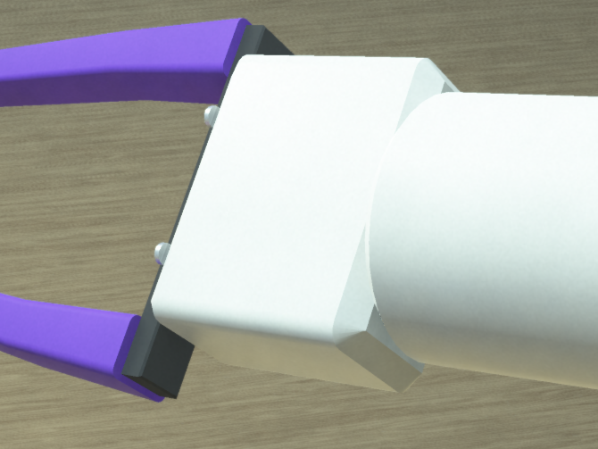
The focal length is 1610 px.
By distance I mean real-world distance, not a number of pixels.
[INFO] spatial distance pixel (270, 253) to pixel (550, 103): 6.6 cm.
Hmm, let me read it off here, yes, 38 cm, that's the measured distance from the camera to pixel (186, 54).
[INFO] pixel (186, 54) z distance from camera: 38 cm.
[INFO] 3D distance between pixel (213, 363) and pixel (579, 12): 169.5 cm.
